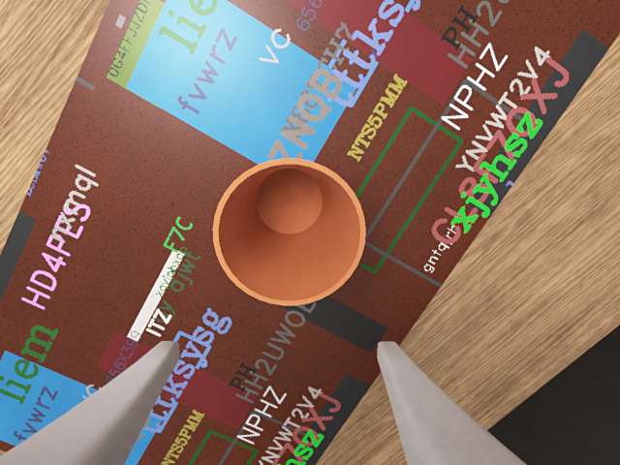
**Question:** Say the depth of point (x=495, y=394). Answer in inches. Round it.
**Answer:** 15

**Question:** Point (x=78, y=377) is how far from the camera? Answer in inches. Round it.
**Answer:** 14

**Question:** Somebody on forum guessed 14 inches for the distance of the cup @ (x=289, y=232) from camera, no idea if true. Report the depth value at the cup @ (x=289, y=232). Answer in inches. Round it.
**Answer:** 13

